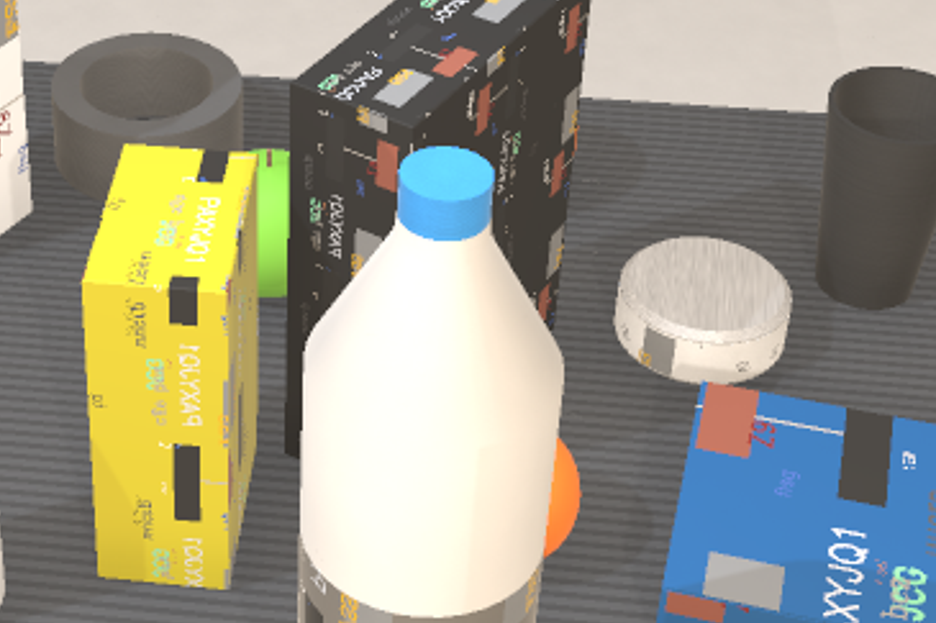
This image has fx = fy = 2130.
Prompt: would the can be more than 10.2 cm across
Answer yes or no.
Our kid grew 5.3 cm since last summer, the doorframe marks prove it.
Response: No.

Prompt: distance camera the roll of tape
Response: About 125.1 cm.

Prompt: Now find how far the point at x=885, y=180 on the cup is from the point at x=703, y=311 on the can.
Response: About 11 cm.

